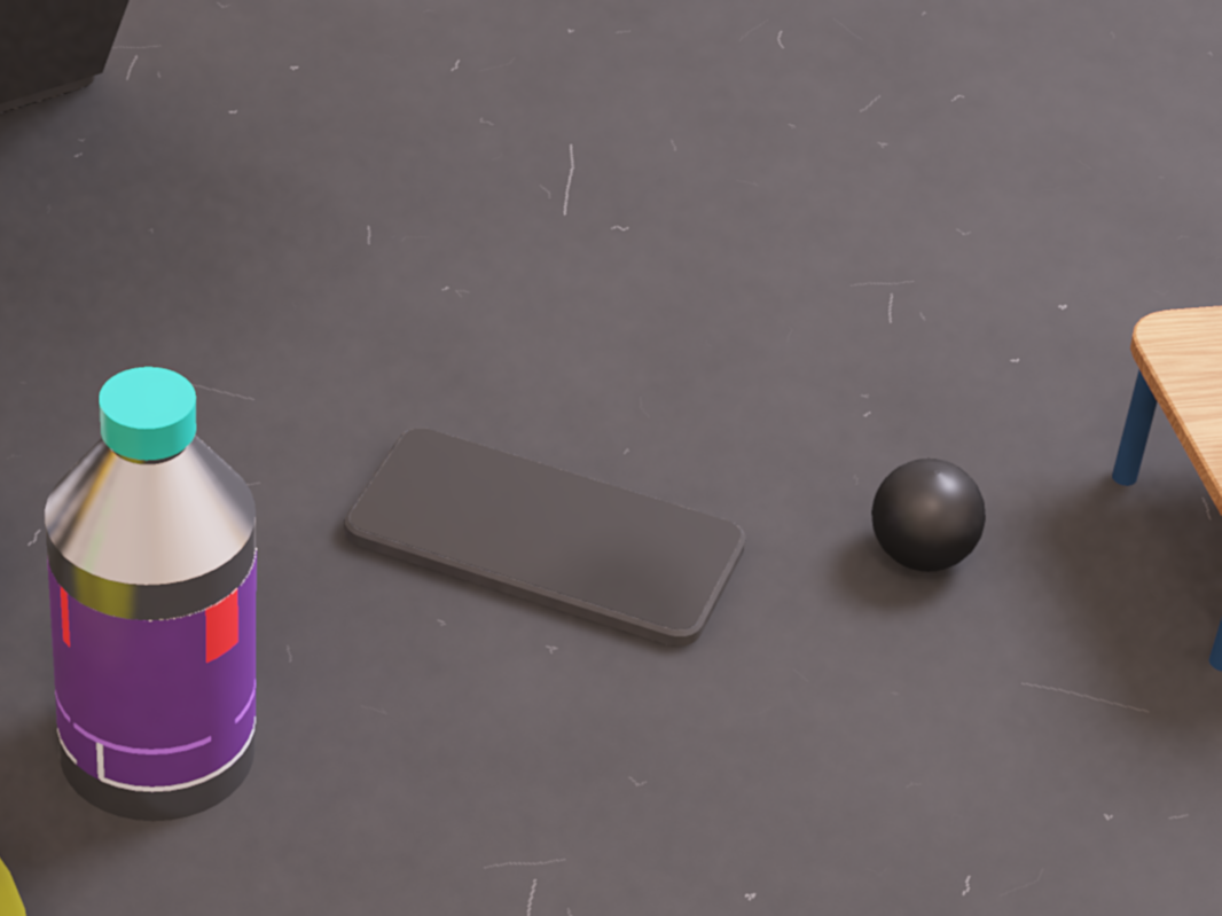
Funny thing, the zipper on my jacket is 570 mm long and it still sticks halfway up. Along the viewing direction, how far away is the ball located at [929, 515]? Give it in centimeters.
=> About 109.5 cm.
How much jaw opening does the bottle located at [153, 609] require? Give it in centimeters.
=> About 6.7 cm.
